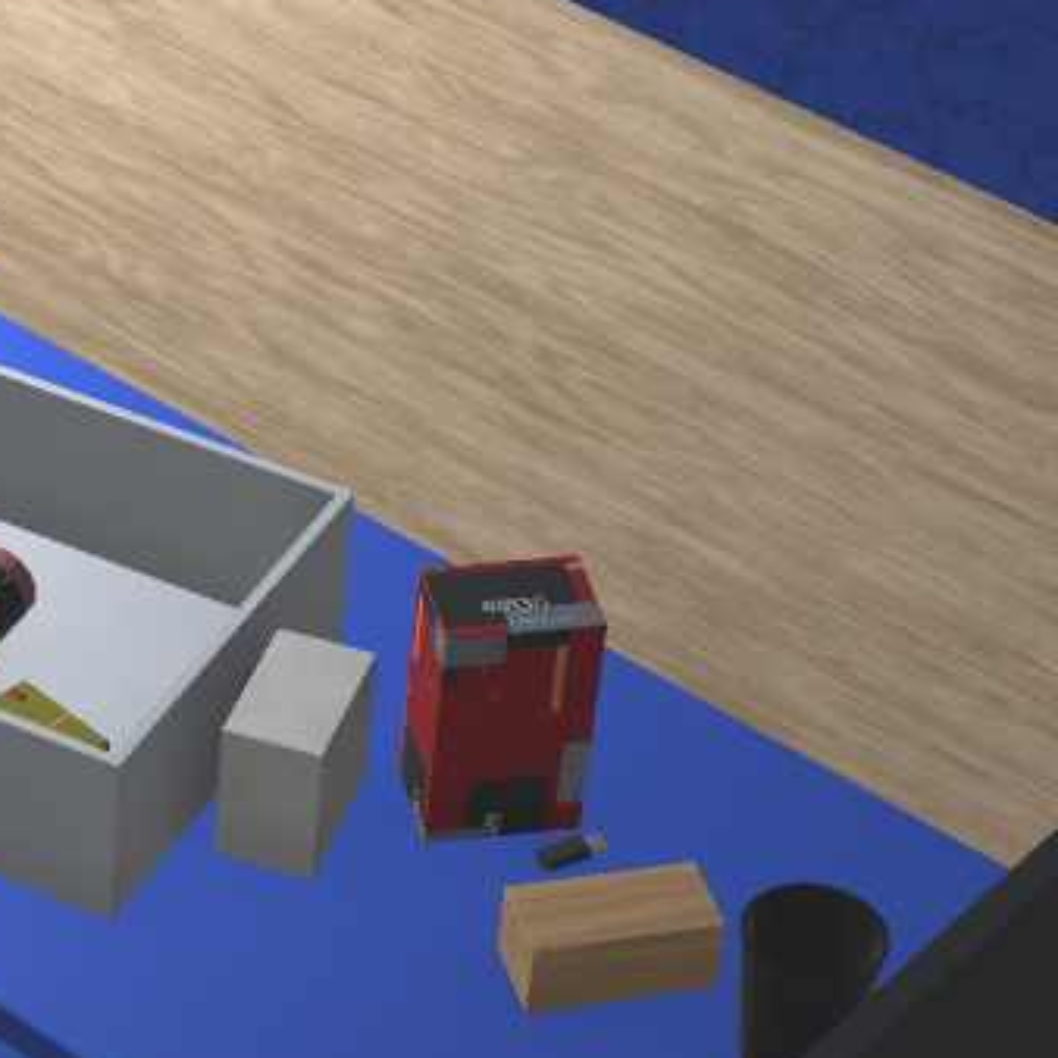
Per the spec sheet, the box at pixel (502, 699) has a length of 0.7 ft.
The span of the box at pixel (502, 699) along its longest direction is 0.7 ft.
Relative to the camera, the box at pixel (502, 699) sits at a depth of 10.6 ft.
